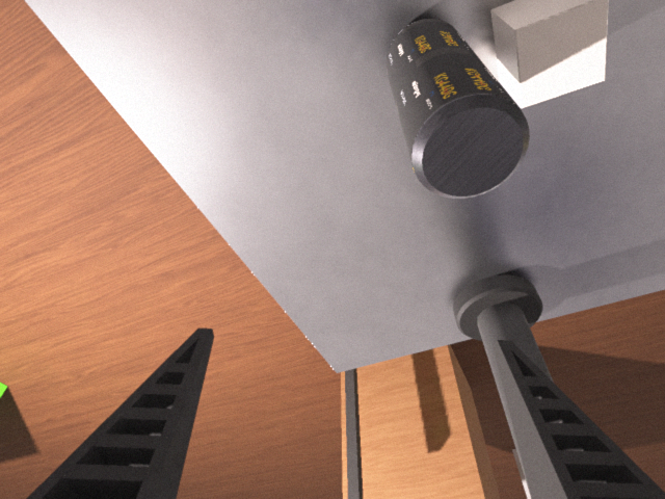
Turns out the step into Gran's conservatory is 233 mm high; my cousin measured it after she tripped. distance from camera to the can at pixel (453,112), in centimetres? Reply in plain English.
The can at pixel (453,112) sits 17.7 centimeters from the camera.
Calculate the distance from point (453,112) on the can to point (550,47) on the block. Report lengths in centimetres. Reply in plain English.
Measured in 3D, the distance from point (453,112) on the can to point (550,47) on the block is 11.2 centimeters.
